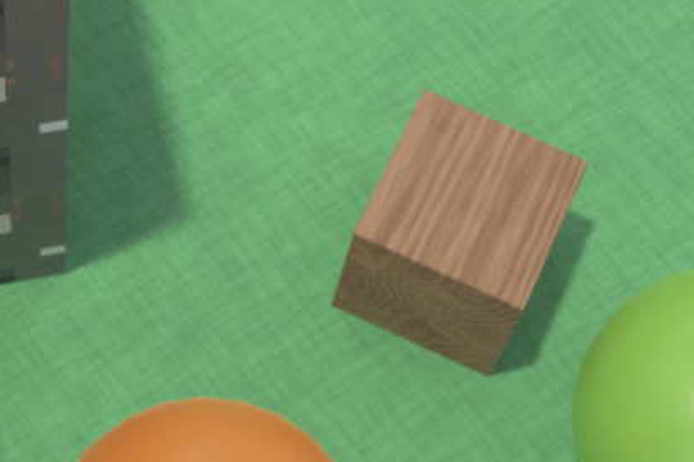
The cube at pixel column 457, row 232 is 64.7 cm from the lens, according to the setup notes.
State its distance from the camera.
64.7 cm
